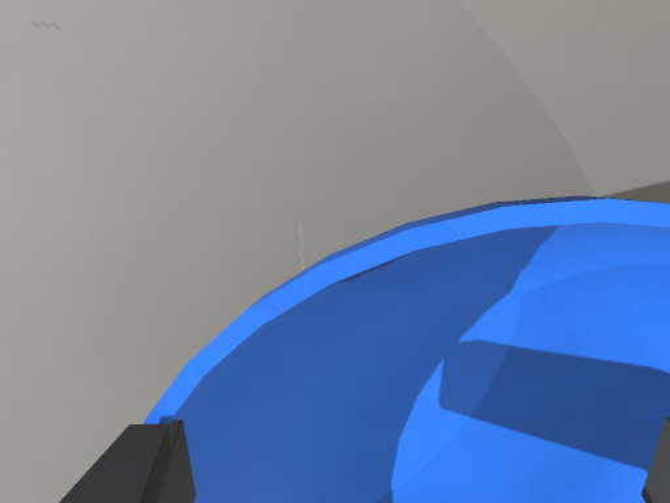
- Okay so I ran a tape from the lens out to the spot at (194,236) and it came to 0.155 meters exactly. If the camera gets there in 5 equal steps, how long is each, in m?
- That comes to 0.031 meters.
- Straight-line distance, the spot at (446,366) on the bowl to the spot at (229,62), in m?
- Straight line: 0.094 meters.
